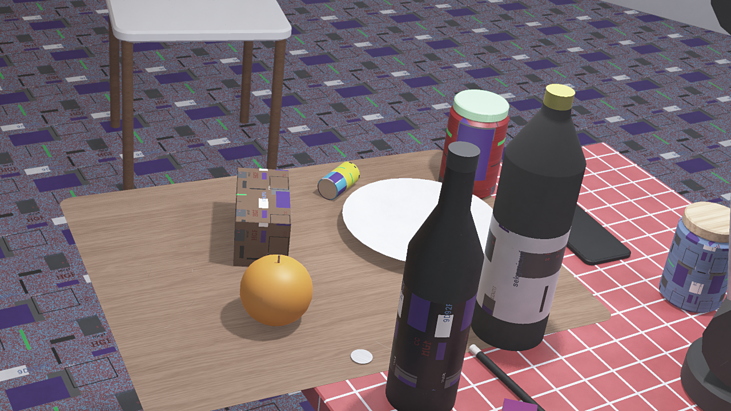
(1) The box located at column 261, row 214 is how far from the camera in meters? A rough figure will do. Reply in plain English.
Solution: Close to 1.28 metres.
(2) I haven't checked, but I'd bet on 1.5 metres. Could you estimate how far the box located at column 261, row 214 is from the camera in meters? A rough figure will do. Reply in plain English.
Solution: Approximately 1.28 metres.
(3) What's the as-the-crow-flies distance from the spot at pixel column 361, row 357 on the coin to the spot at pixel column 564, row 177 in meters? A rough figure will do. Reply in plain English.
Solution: Roughly 0.3 metres.
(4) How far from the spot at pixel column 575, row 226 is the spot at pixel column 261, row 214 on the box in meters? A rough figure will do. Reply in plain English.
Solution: ~0.45 metres
